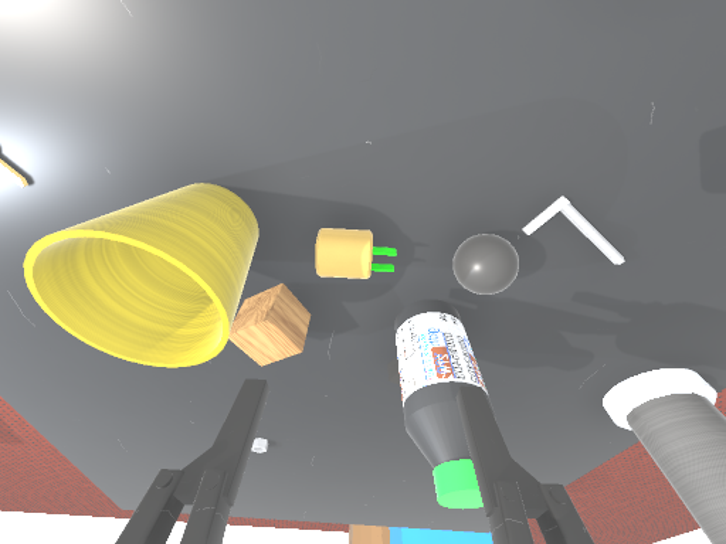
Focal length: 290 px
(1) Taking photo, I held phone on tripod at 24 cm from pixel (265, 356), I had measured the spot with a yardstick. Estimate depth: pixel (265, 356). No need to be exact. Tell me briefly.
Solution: No need to estimate: it's 24 cm.
